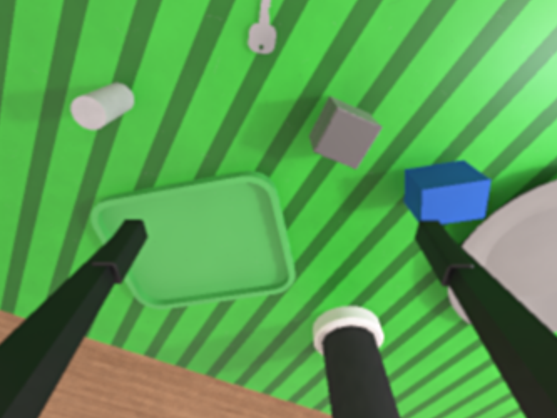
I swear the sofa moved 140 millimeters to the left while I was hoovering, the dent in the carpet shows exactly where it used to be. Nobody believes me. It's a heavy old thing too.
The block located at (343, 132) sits 235 millimeters from the camera.
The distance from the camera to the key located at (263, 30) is 224 millimeters.
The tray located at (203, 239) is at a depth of 342 millimeters.
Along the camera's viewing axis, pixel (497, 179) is 306 millimeters out.
